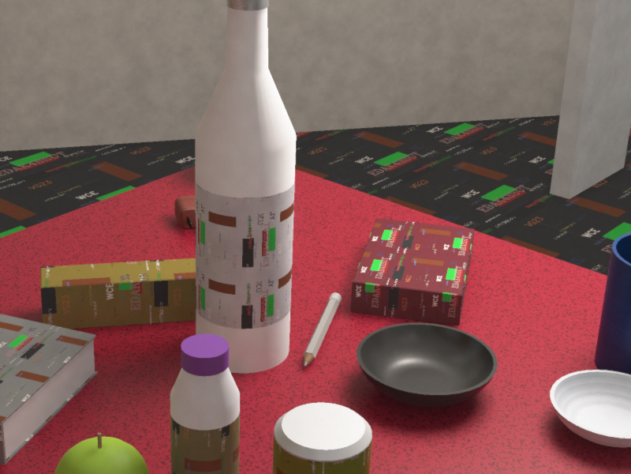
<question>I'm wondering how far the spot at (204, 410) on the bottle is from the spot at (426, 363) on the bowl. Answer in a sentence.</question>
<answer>The Euclidean distance from the spot at (426, 363) on the bowl to the spot at (204, 410) on the bottle measures 10.6 inches.</answer>
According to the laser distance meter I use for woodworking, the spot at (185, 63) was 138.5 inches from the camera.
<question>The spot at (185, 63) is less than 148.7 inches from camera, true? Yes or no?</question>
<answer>Yes</answer>
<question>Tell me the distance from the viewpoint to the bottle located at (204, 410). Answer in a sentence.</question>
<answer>The camera is separated from the bottle located at (204, 410) by 30 inches.</answer>
